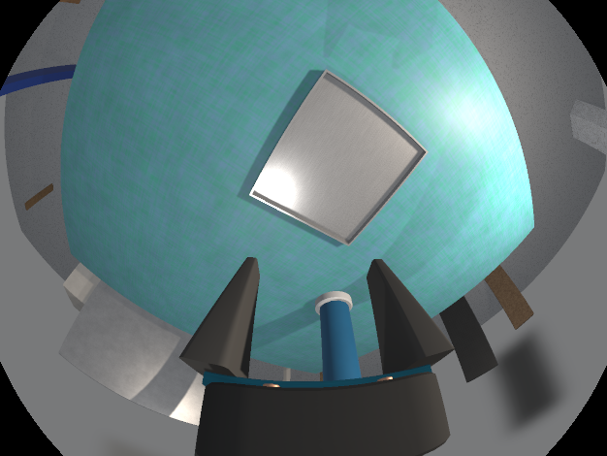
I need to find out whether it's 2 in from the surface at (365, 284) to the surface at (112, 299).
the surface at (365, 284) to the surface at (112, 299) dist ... 48.9 in
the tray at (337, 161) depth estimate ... 11.4 in
